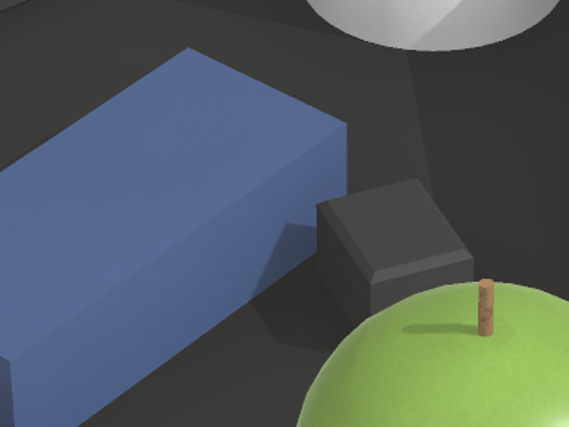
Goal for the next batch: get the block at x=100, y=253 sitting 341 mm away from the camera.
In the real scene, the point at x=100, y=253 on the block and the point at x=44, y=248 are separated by 10 mm, point to point.
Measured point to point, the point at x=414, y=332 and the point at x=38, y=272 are 95 mm apart.
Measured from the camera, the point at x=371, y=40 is 845 mm away.
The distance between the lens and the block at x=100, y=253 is 749 mm.
